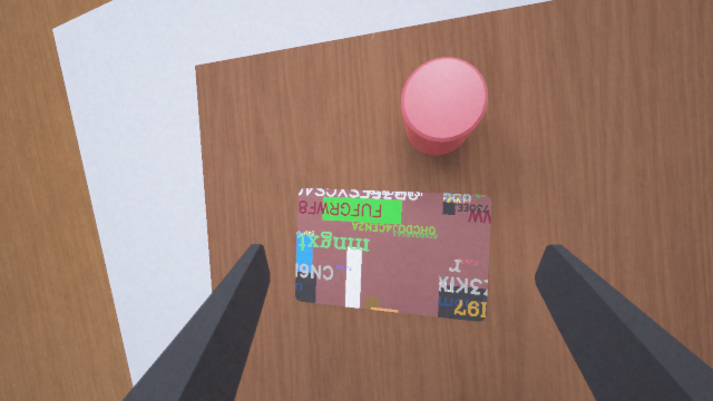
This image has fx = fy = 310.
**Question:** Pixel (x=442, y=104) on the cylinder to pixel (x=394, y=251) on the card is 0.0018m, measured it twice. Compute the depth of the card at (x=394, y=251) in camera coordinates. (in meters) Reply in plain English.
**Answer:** It's about 0.138m away.

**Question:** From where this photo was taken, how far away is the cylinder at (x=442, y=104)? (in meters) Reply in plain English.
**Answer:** Roughly 0.098m from the viewpoint.

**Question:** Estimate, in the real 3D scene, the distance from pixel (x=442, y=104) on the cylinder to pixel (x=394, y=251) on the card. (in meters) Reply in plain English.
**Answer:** 0.0018m can't be right. It looks like about 0.067m.

